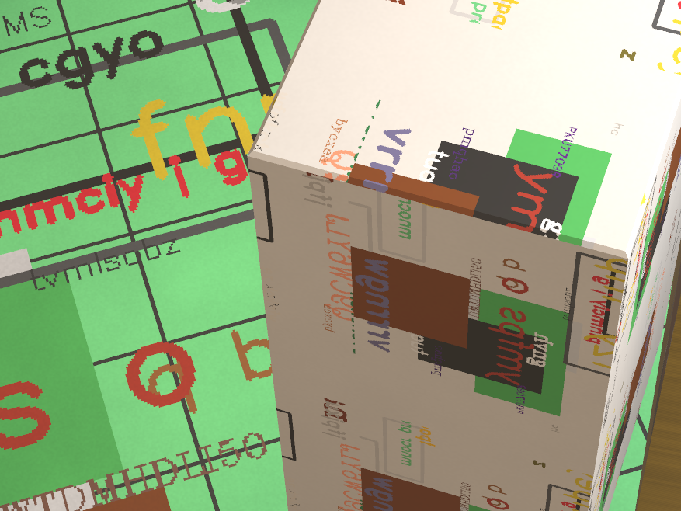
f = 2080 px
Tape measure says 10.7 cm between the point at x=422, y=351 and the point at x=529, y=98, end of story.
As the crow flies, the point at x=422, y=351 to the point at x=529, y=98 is 10.7 cm.
